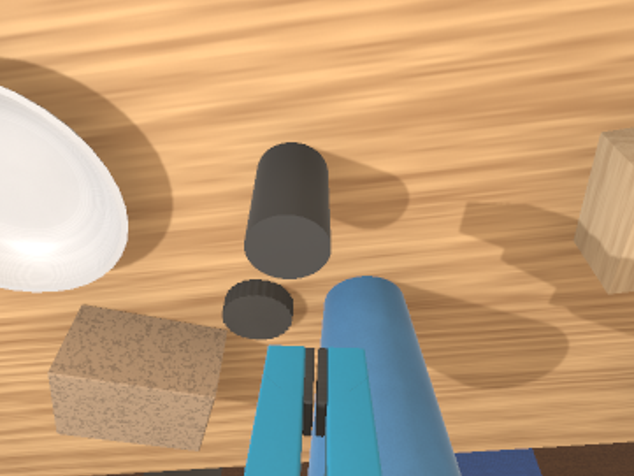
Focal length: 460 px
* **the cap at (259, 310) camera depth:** 25.1 cm.
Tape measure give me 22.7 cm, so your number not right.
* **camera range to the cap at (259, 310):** 22.7 cm.
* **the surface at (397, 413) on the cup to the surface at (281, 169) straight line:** 9.8 cm.
